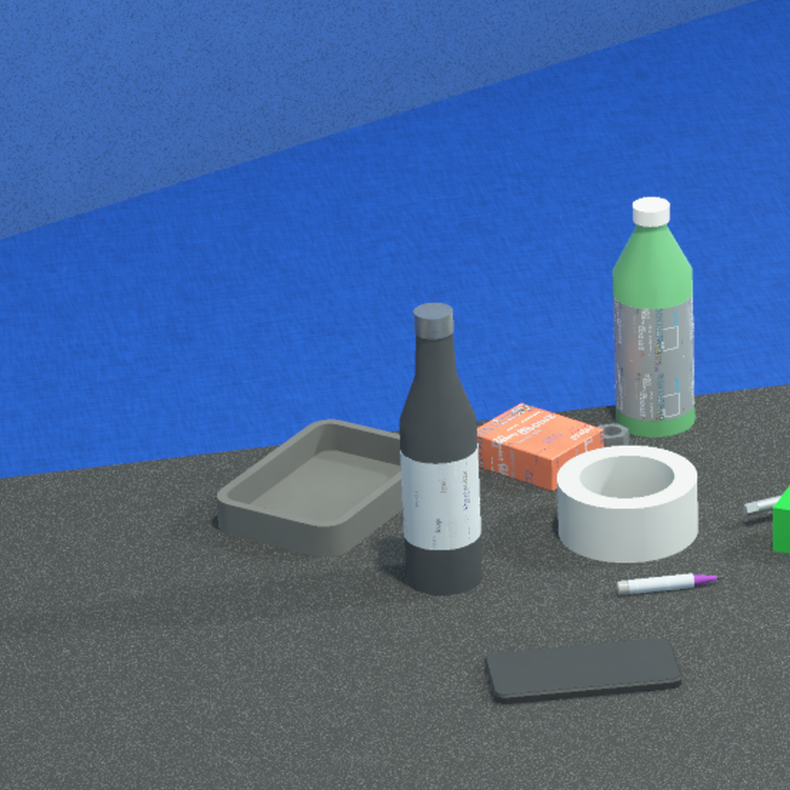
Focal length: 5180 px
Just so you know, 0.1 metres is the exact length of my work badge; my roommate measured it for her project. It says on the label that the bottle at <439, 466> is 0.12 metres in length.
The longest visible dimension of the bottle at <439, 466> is 0.12 metres.
